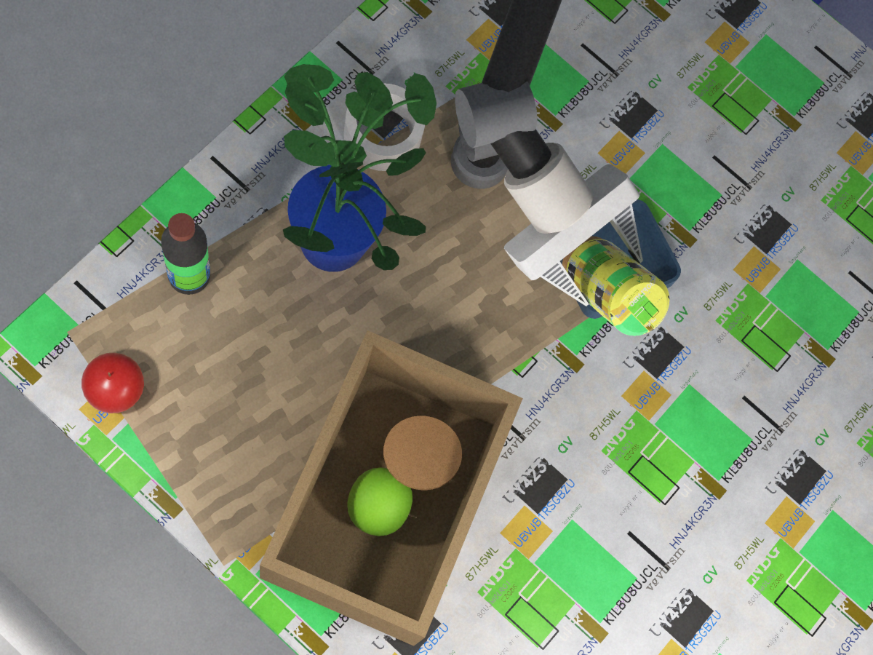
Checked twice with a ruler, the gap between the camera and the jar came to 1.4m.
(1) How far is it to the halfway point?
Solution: 0.7m
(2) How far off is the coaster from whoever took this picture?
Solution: 1.64m
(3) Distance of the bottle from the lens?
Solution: 1.61m
